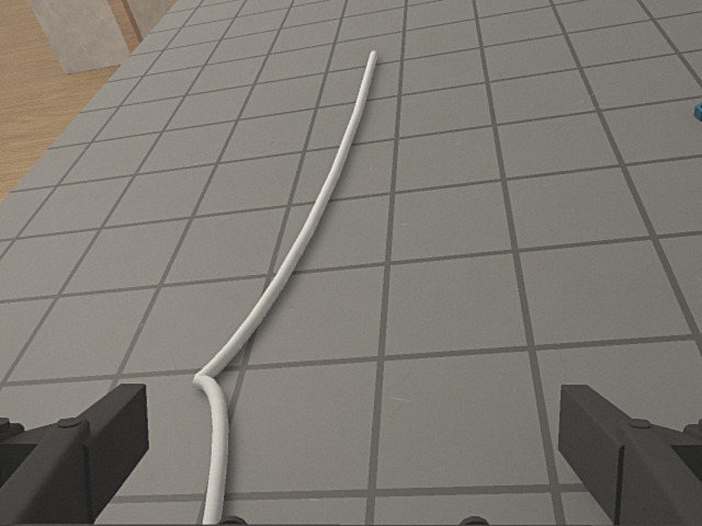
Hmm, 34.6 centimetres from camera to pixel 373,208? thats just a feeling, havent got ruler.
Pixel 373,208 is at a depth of 28.2 centimetres.
